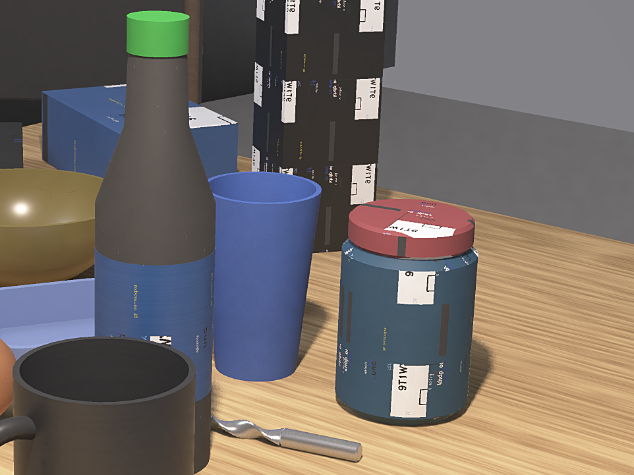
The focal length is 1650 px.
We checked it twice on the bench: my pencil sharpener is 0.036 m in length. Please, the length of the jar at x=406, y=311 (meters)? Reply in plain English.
It's 0.127 m long.
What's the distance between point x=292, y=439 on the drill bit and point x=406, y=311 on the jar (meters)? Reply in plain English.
roughly 0.091 m
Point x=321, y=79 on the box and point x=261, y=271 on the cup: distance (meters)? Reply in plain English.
Just about 0.263 m.
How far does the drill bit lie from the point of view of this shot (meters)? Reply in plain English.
Its depth is about 0.87 m.
